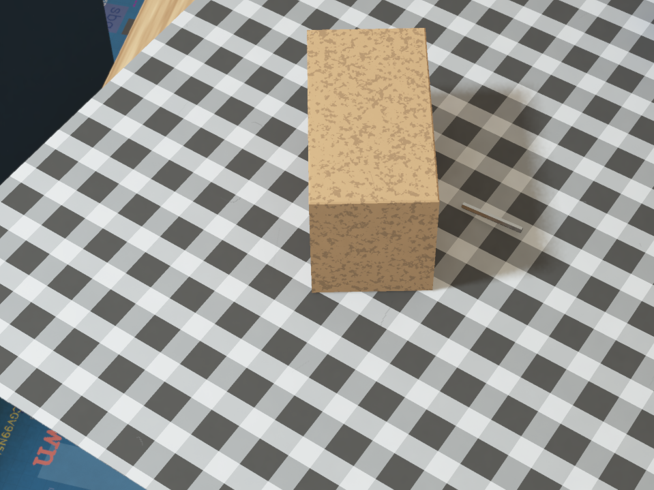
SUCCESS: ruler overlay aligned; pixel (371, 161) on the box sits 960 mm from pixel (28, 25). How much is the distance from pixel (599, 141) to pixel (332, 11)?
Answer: 192 mm
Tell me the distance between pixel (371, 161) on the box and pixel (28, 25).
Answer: 960 mm
